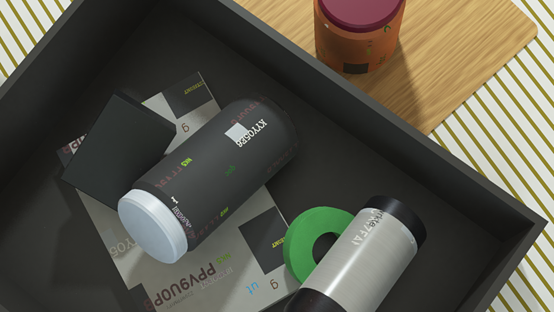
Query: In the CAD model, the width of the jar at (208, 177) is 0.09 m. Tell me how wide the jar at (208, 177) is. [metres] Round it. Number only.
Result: 0.09
